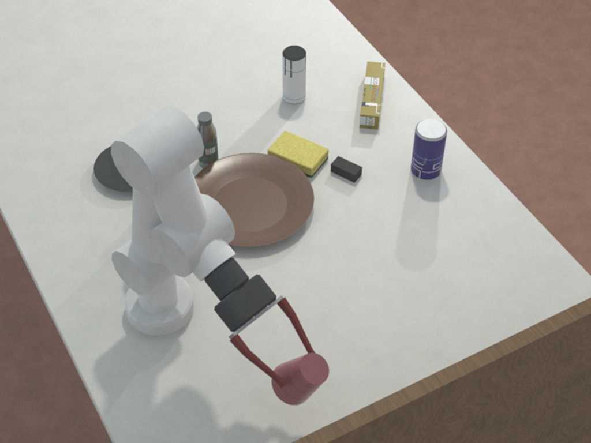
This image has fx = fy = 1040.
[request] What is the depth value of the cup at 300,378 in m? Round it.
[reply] Approx. 1.7m.
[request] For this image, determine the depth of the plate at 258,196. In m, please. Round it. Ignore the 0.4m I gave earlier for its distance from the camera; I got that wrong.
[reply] Approx. 2.2m.
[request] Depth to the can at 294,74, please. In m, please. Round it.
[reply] Approx. 2.3m.
